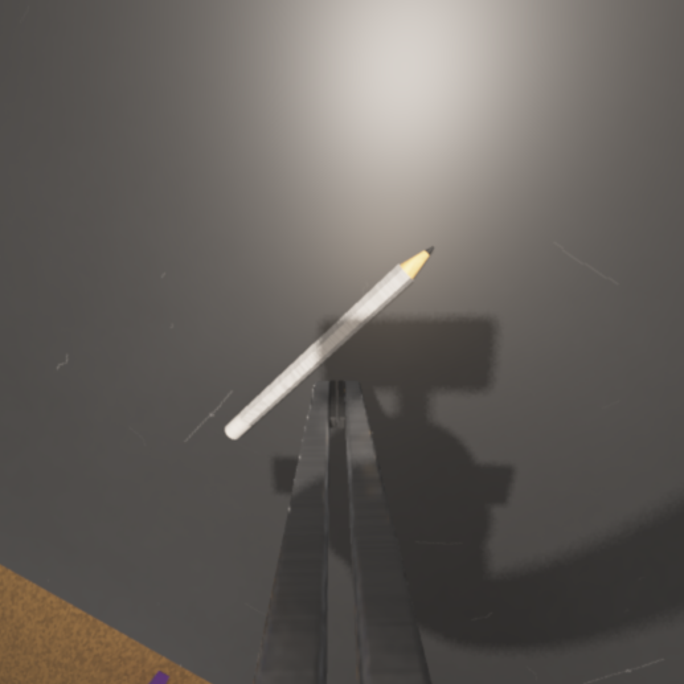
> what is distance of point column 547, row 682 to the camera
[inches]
8.2 inches
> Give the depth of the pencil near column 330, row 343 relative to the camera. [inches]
5.8 inches
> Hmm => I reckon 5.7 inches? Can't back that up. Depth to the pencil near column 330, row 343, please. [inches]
5.8 inches
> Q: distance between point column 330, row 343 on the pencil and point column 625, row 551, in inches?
6.9 inches
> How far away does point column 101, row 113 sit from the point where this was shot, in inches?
5.5 inches
